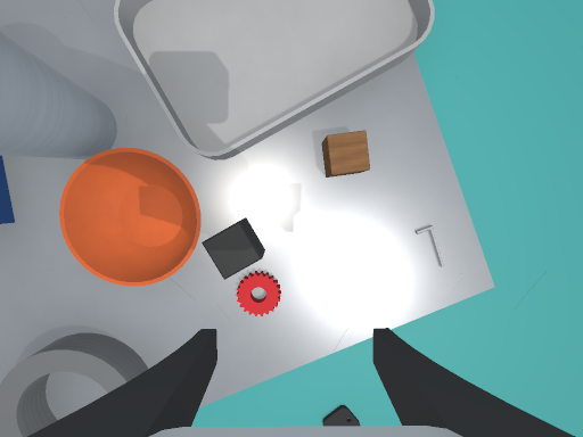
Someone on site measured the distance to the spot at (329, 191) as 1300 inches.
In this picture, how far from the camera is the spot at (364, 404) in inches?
~9.1 inches
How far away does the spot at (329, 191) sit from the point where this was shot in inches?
I think there's been a mix-up: it looks like 8.3 inches, not 1300 inches.
